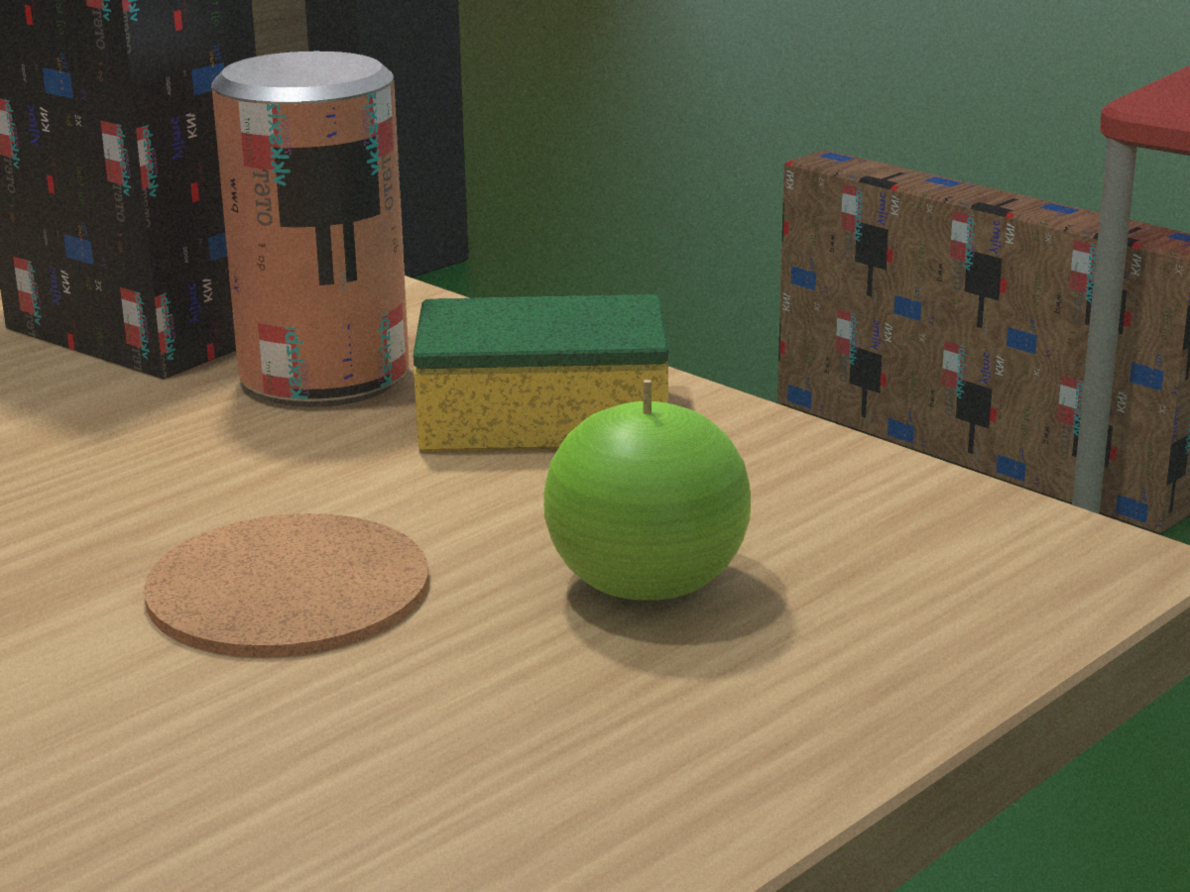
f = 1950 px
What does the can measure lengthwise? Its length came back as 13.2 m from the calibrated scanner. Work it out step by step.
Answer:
13.2 m can't be right, so I'll go by the picture.
Distance from the camera ≈ 72.8 cm
Opposite edges: (301, 51), (320, 405)
Apparent span = √((320 − 301)² + (405 − 51)²) = 355 px
True span = distance from the camera × apparent span ÷ focal length = 72.8 × 355 ÷ 1950 = 13.3 cm
